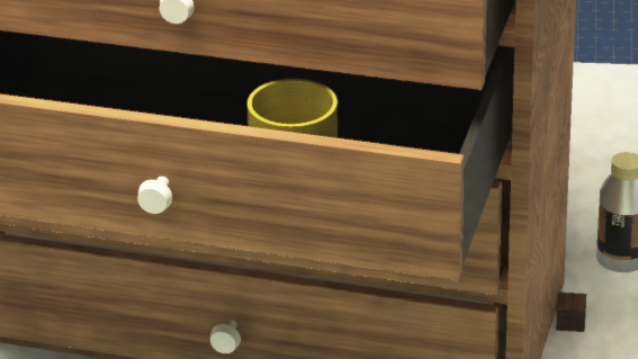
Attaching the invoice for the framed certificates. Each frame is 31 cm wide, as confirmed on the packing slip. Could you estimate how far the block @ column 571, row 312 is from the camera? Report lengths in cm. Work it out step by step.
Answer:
Actual size ≈ 2.6 cm
Opposite edges: (558, 311), (586, 312)
Size in the image = √((586 - 558)² + (312 - 311)²) = 28 px
Focal length ≈ 2540 px
Distance = focal length · actual size / size in the image = 2540 · 2.6 / 28 = 235.9 cm
